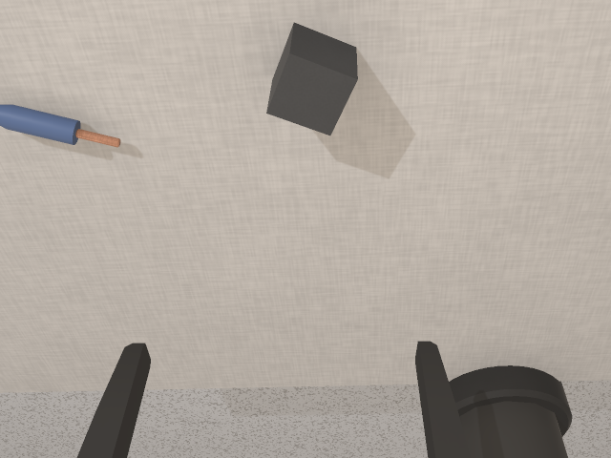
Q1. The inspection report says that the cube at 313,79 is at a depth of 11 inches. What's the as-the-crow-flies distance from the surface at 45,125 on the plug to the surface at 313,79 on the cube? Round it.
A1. Approximately 6 inches

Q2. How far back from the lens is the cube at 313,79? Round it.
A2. 11 inches

